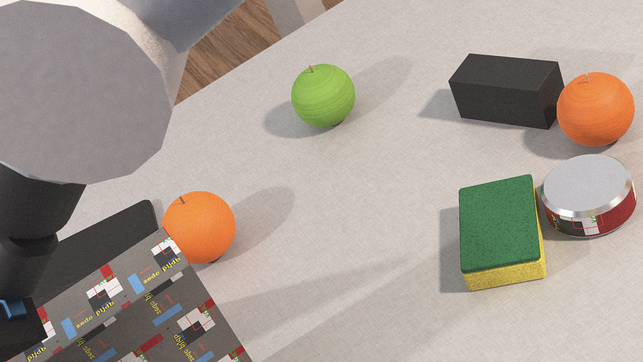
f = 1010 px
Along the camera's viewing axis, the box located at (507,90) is 106.8 centimeters out.
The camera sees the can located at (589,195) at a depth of 93.6 centimeters.
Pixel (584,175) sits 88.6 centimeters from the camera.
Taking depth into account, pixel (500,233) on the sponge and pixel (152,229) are 40.1 centimeters apart.
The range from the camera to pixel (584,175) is 88.6 centimeters.
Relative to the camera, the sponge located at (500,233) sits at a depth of 87.6 centimeters.
